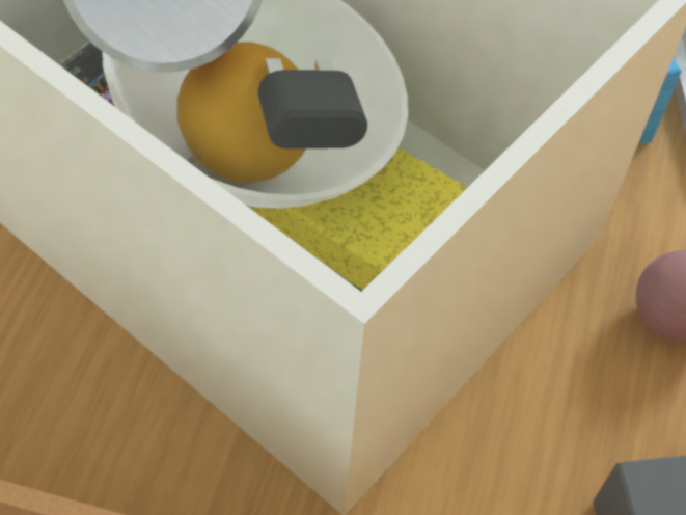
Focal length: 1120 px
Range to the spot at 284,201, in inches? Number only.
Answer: 19
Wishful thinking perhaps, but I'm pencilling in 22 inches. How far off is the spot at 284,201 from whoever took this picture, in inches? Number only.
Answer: 19
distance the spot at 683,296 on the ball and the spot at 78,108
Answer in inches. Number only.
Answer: 11.2
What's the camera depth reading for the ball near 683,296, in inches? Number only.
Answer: 20.2
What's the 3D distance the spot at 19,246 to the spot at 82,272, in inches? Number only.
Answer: 2.2
